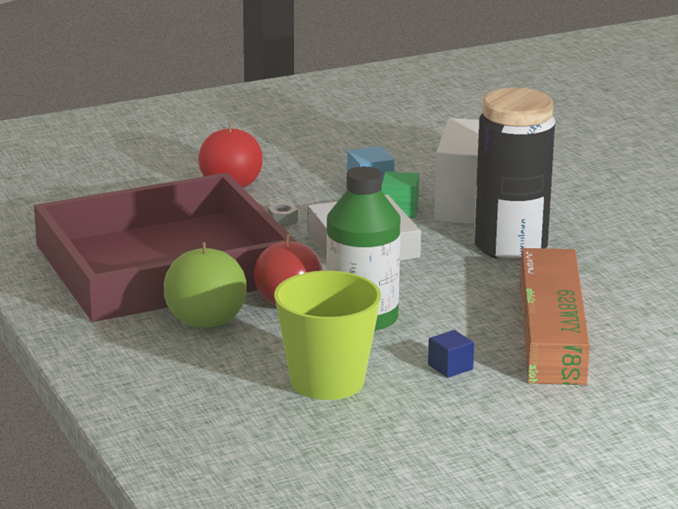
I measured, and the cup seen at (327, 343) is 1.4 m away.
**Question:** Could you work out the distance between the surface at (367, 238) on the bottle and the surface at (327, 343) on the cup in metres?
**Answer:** 0.12 m

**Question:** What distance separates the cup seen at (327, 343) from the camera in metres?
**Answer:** 1.4 m

